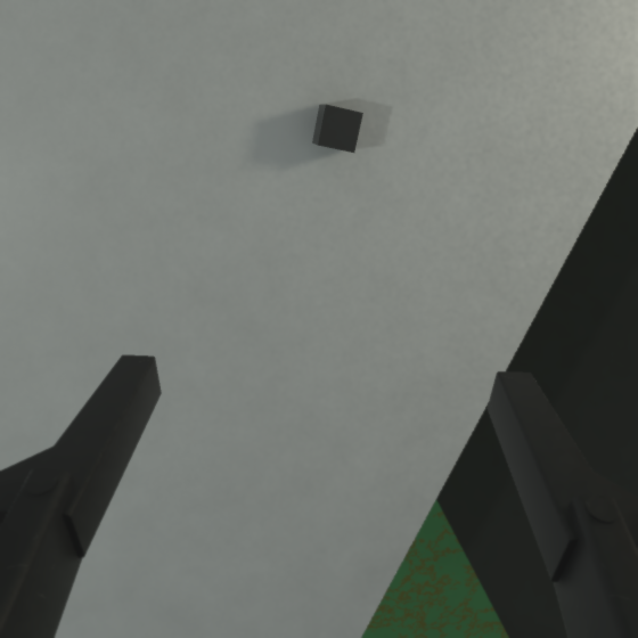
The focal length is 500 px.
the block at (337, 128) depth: 300 millimeters
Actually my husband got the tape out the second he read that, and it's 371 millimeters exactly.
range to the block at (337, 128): 371 millimeters
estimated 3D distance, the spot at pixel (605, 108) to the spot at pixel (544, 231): 111 millimeters
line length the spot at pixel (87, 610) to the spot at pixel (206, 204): 465 millimeters
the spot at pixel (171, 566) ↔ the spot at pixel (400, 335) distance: 353 millimeters
